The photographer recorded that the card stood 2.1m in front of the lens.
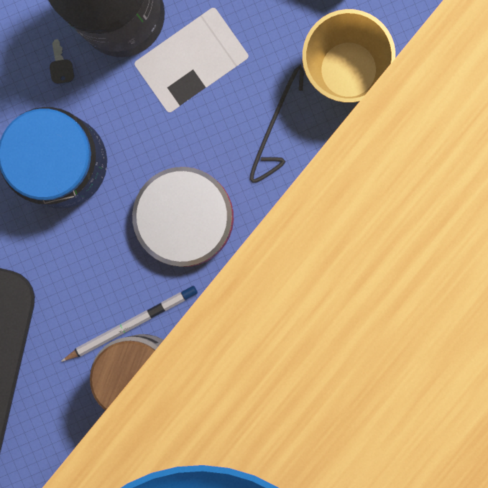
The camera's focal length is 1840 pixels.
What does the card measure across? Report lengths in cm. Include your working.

Depth ≈ 210.0 cm (your figure)
Edge pixels: (173, 34), (209, 85)
Apparent size = √((209 − 173)² + (85 − 34)²) = 62 px
True size = depth × apparent size ÷ focal length = 210.0 × 62 ÷ 1840 = 7.1 cm
